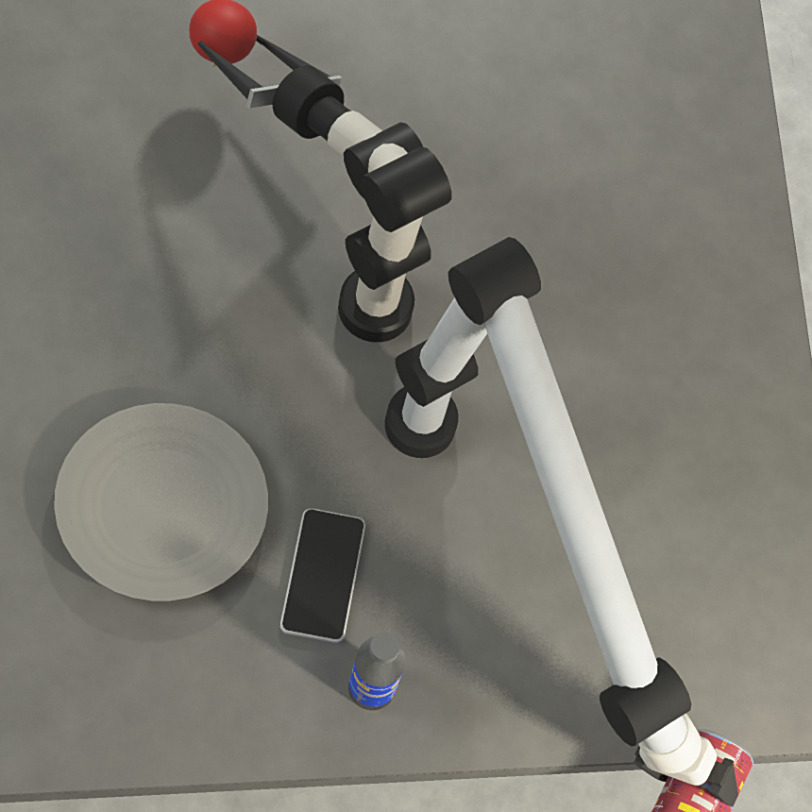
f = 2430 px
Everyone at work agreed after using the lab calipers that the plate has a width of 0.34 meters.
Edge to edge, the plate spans 0.34 meters.
